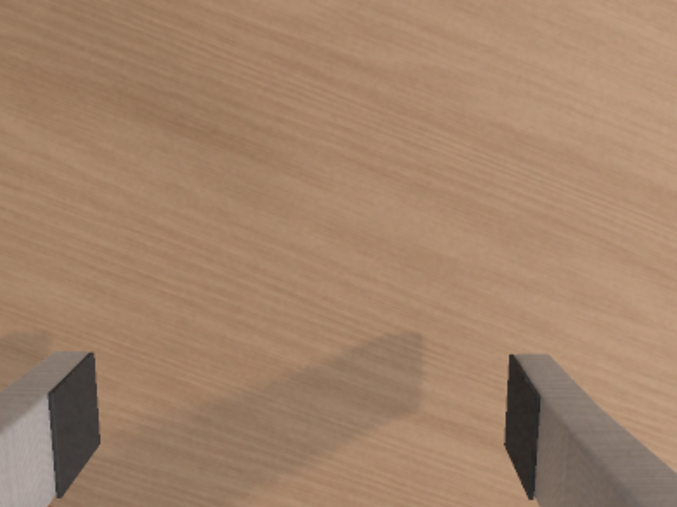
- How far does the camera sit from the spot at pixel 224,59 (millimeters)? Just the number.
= 182
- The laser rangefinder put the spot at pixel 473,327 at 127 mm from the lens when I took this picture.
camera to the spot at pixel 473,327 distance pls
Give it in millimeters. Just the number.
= 127
